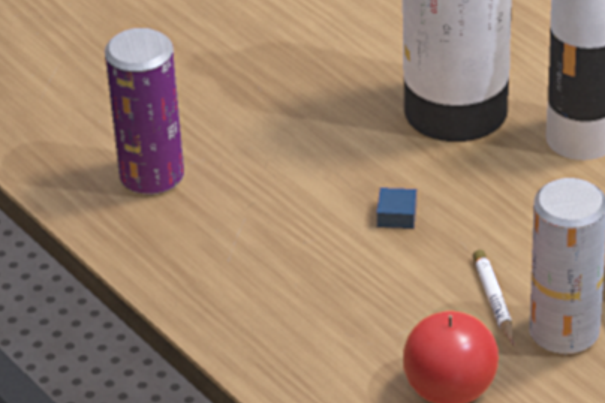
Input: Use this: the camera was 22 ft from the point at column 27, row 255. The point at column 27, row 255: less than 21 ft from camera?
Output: nope
